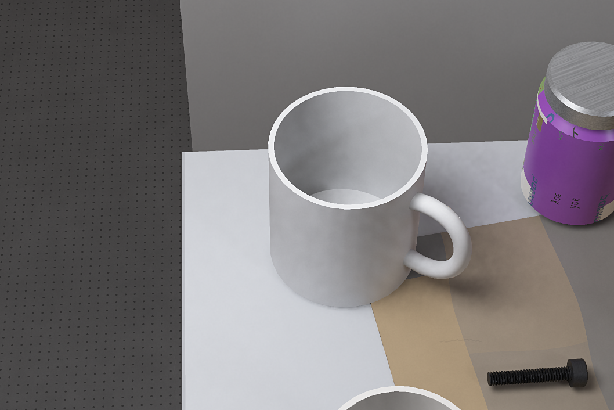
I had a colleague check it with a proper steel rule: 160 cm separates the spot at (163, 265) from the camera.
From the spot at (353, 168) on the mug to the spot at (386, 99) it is 6.7 cm.
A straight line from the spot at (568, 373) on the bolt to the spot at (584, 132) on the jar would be 12.7 cm long.
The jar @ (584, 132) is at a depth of 75.9 cm.
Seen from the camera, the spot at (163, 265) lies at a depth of 160 cm.
